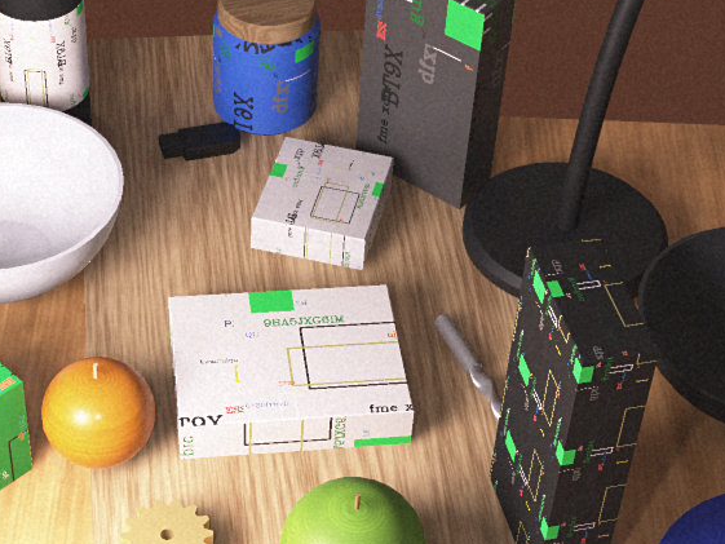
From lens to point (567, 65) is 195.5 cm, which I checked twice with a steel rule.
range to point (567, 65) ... 195.5 cm
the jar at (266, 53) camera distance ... 87.1 cm
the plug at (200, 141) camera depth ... 89.3 cm
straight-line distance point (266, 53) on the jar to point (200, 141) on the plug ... 5.8 cm
